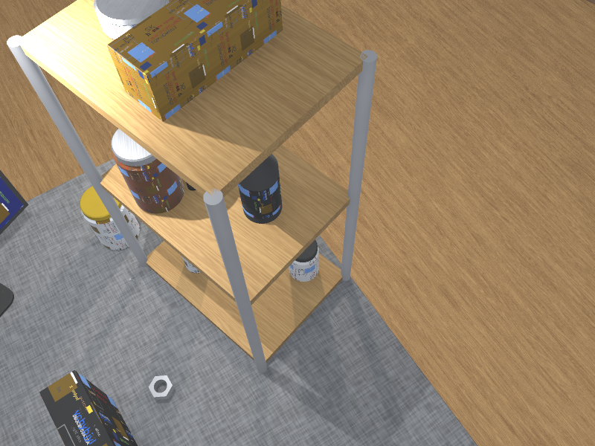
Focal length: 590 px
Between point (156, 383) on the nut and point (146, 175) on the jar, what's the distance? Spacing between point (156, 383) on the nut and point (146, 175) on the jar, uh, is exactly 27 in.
27 in.
